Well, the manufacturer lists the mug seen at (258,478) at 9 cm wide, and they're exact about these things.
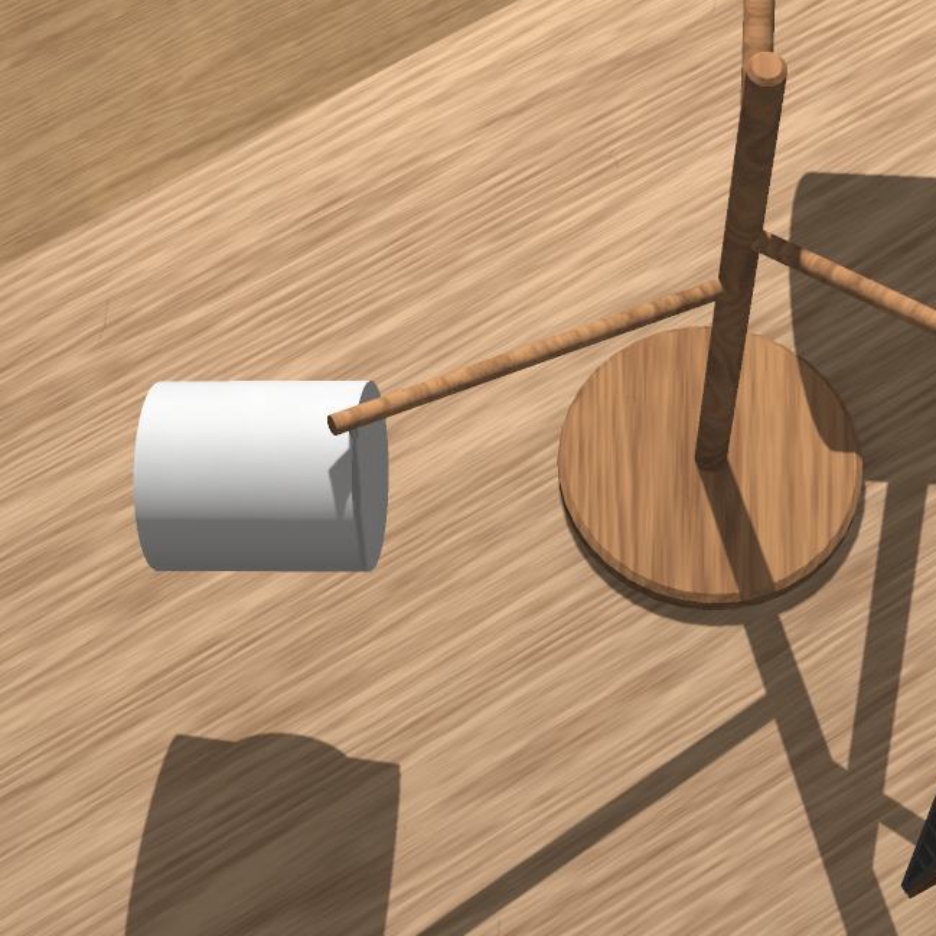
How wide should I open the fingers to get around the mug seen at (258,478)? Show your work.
Real span ≈ 9.0 cm (your figure)
There's nothing to calculate: the width is 9.0 cm.
